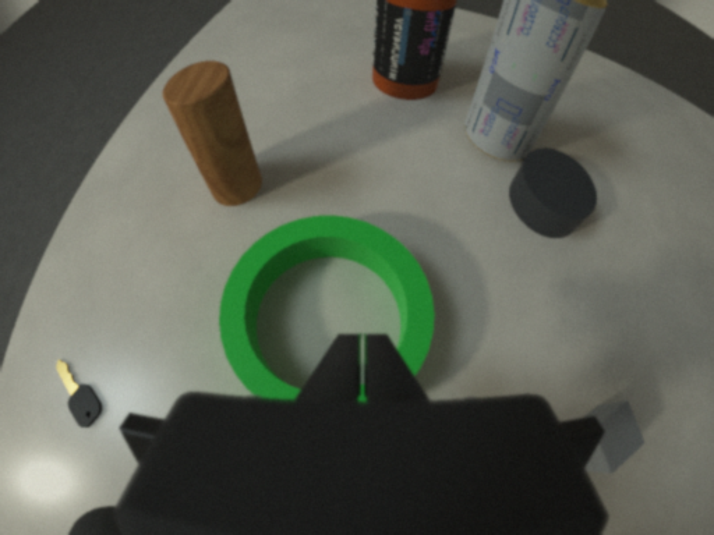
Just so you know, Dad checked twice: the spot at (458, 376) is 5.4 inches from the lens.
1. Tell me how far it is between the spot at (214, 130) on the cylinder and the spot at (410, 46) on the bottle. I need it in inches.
around 4.4 inches
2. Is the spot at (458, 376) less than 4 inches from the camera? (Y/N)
N
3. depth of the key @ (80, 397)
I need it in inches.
around 4.9 inches
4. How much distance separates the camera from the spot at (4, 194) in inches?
around 32.3 inches
